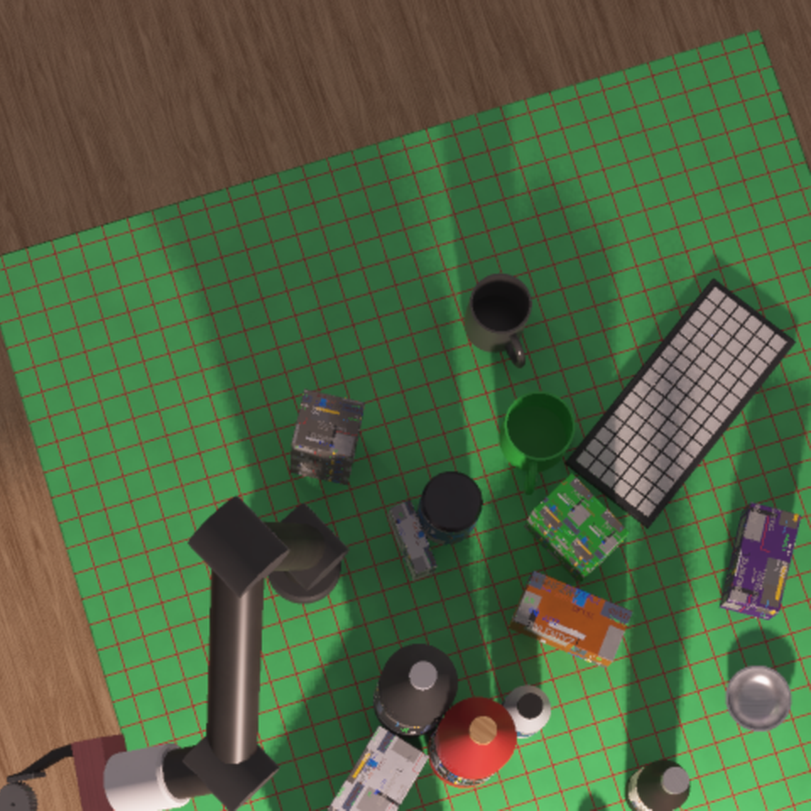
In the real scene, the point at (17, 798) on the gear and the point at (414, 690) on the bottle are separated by 0.46 metres, point to point.
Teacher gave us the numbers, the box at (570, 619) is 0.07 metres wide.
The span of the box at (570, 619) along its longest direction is 0.12 metres.
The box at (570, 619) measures 0.07 metres across.
